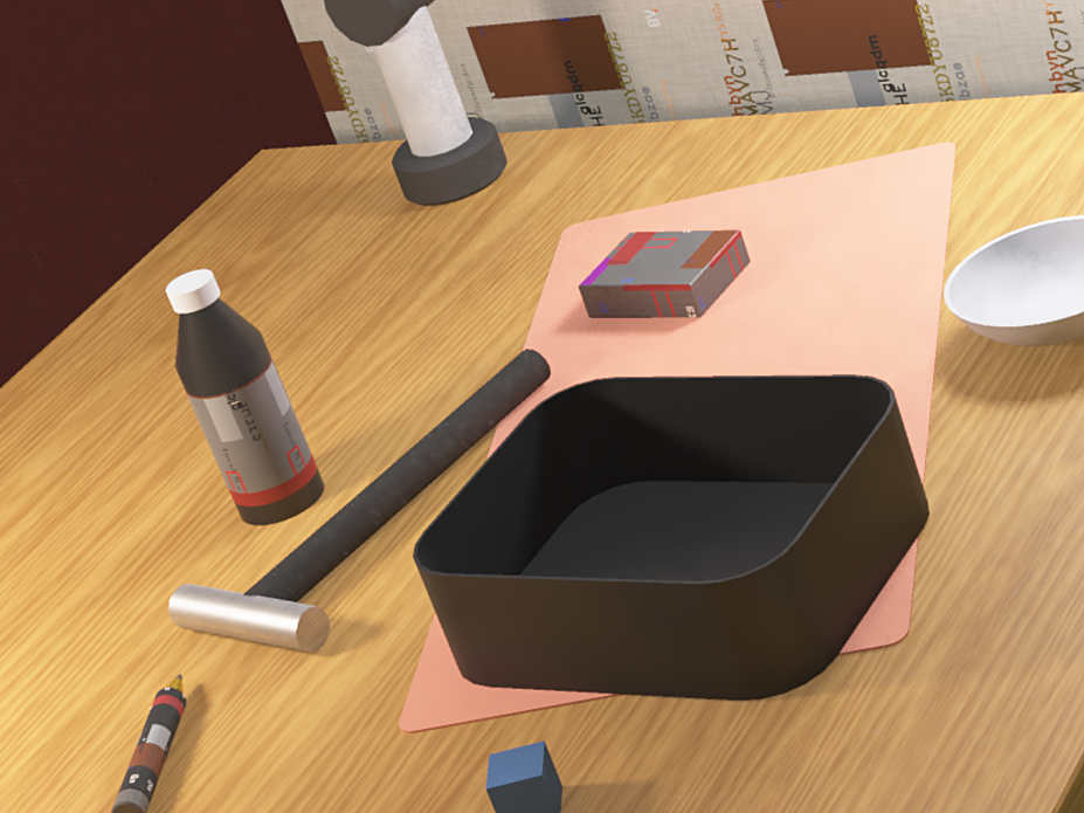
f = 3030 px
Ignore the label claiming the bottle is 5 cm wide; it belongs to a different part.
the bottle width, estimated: 6 cm
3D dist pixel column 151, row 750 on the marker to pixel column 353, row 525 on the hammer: 21 cm
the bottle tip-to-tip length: 17 cm
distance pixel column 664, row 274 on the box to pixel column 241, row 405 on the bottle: 30 cm
